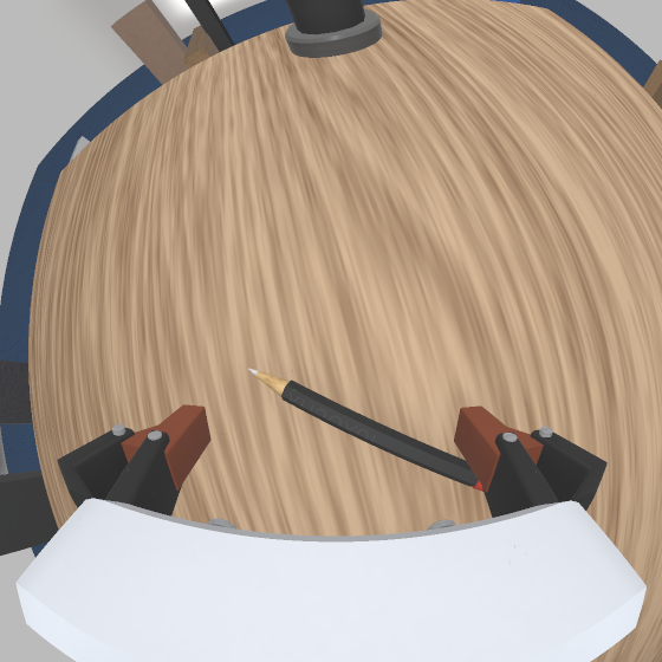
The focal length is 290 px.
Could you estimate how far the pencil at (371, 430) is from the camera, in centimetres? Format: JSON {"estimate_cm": 11.7}
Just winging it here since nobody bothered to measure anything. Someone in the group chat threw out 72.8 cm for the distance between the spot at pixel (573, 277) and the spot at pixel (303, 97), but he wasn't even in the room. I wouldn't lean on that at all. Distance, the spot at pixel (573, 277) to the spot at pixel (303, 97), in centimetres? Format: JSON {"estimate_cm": 21.2}
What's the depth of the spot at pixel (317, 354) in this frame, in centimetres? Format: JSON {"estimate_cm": 13.7}
